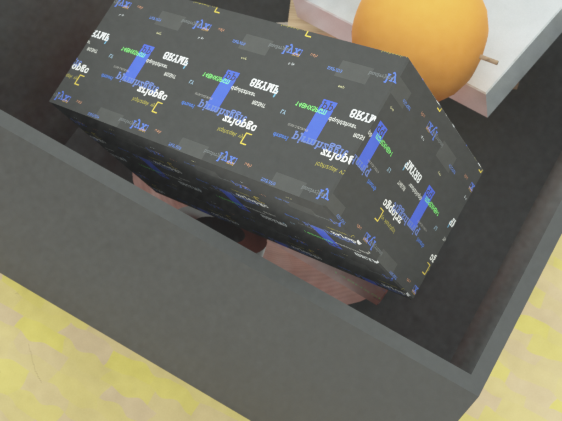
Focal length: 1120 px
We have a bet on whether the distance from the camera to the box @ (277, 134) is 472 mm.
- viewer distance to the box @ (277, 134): 461 mm
